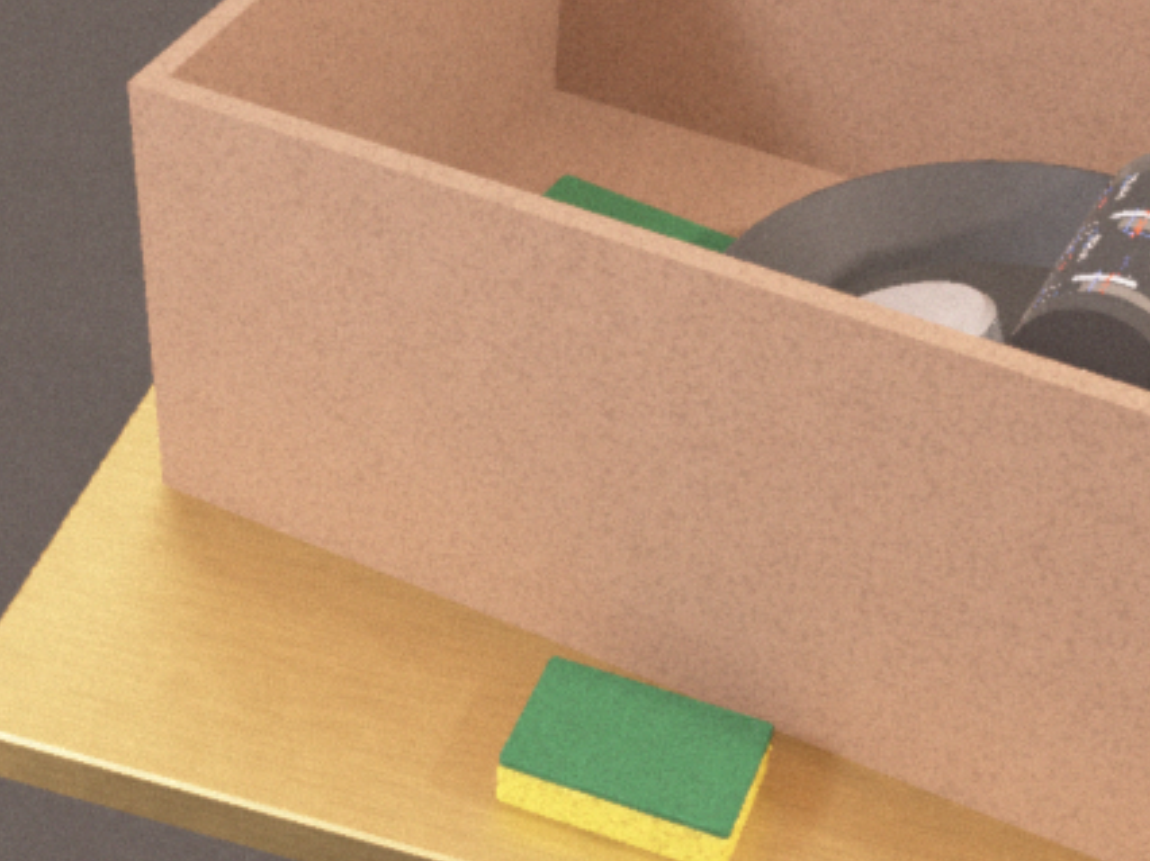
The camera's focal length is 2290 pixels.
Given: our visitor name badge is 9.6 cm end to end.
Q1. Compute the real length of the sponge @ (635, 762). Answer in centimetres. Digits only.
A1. 9.9

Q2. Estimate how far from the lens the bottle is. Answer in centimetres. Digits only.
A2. 90.7

